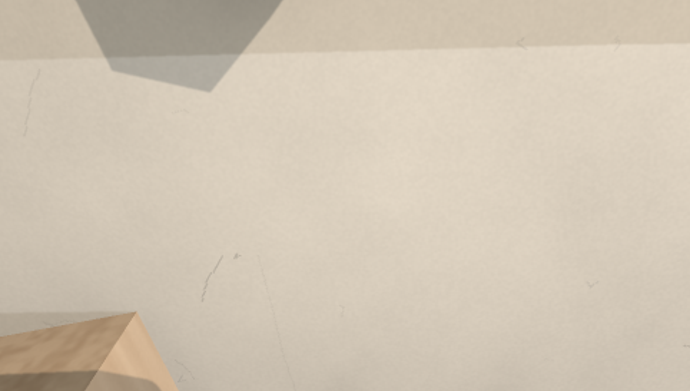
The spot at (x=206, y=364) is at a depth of 11 cm.
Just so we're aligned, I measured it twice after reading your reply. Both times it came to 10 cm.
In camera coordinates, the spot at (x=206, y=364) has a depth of 10 cm.
